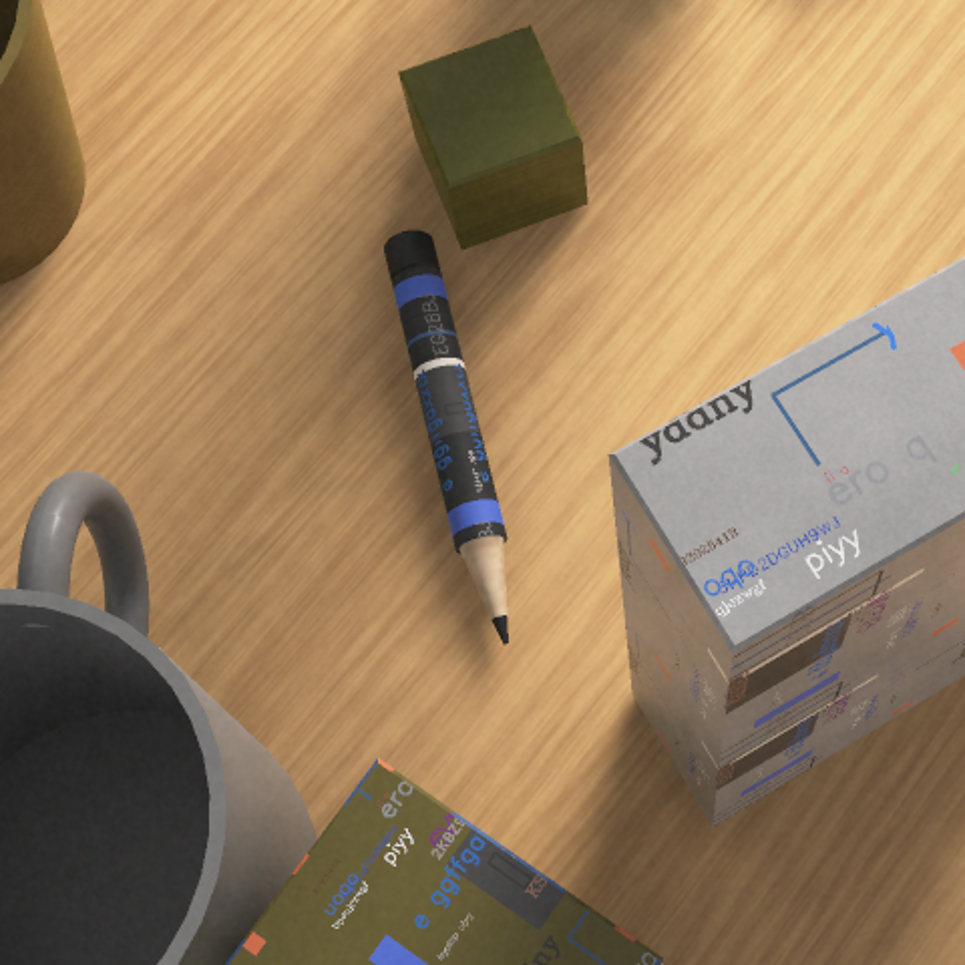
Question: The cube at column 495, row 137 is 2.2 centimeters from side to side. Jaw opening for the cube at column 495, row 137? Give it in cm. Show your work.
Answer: Physical span = 2.2 cm (as stated)
No estimate is needed, so the answer is 2.2 cm.
